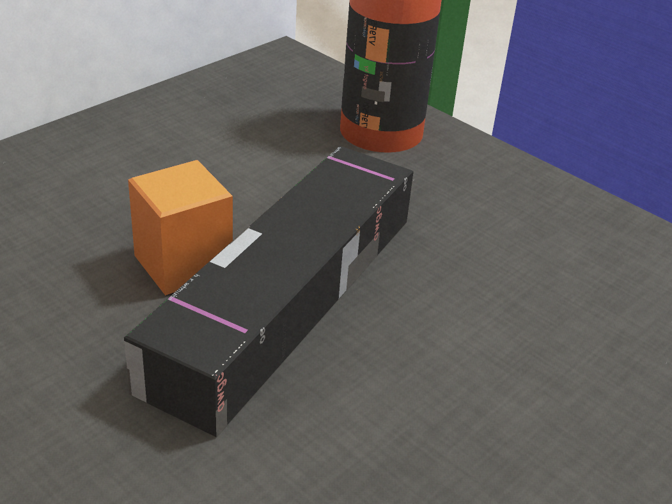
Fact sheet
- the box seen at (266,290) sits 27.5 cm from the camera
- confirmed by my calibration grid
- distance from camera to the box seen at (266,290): 27.5 cm
